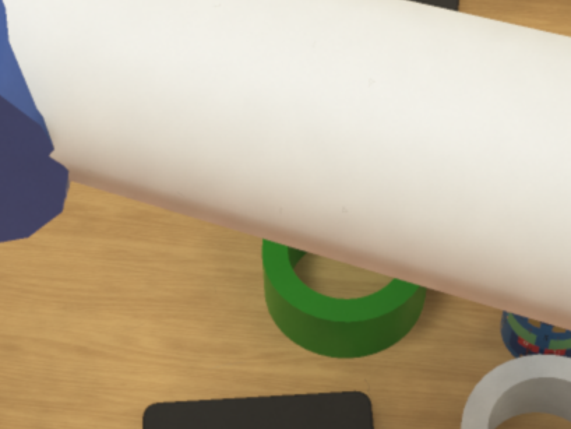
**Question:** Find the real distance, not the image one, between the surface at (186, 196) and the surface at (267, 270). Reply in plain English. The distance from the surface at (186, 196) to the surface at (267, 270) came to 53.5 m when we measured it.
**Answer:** It looks closer to 53.5 cm, so I'd double-check that 53.5 m.

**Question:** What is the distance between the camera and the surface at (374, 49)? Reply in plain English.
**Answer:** 34.4 cm.

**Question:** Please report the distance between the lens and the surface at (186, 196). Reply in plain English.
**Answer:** 37.1 cm from the camera.

